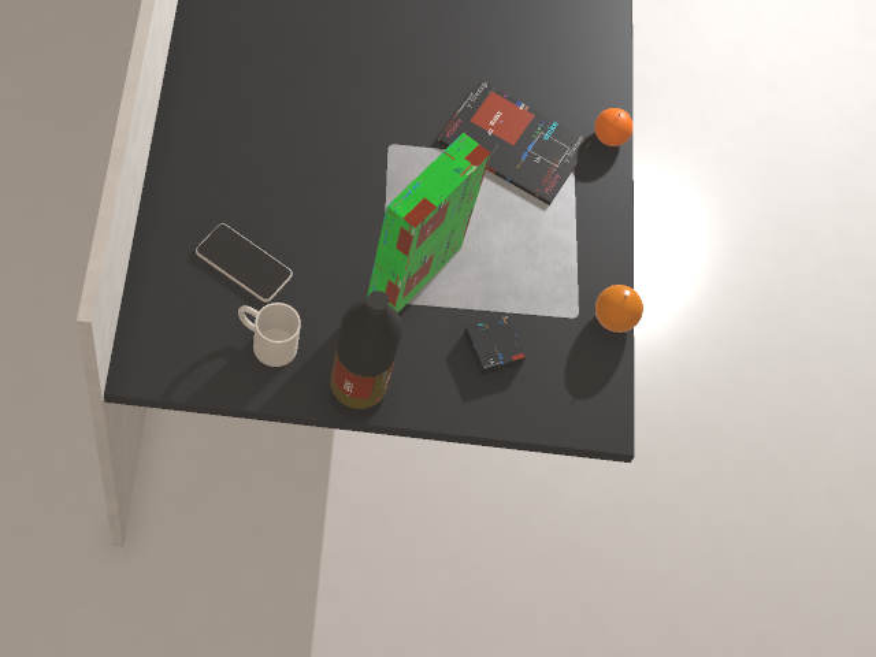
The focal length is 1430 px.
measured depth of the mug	2.28 m
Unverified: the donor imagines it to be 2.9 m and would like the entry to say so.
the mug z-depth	2.28 m
